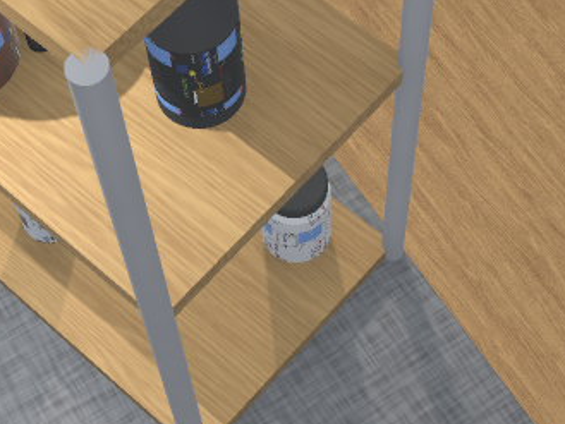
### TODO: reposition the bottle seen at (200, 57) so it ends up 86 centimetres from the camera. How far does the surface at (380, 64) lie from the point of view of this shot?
92.7 centimetres

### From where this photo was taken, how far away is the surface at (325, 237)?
116.9 centimetres

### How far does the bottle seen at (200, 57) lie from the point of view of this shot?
83 centimetres

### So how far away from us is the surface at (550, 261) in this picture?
217 centimetres

